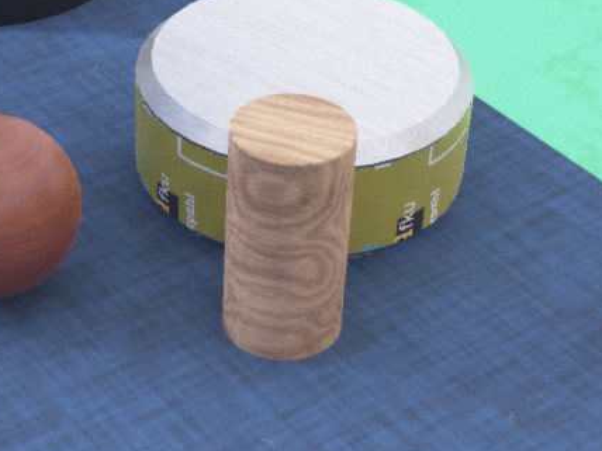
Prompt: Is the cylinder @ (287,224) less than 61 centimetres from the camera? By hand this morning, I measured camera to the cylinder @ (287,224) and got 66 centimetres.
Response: No.

